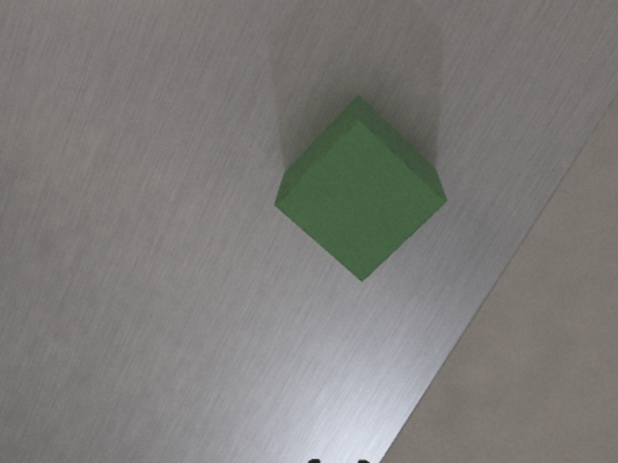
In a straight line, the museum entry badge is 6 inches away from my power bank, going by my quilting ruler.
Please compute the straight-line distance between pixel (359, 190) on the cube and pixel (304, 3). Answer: 3.4 inches
